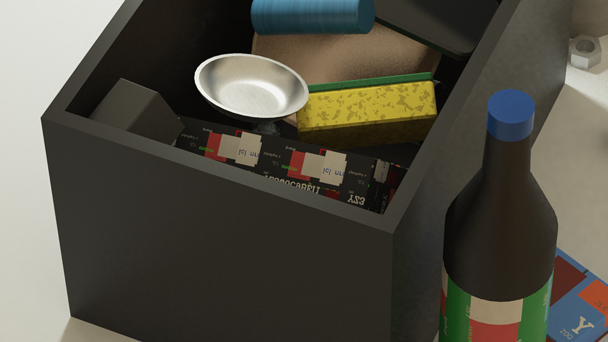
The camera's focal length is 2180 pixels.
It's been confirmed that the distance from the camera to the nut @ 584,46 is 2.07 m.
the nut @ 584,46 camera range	2.07 m
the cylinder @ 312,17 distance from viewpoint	1.84 m
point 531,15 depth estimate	1.82 m
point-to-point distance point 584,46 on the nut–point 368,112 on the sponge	0.36 m
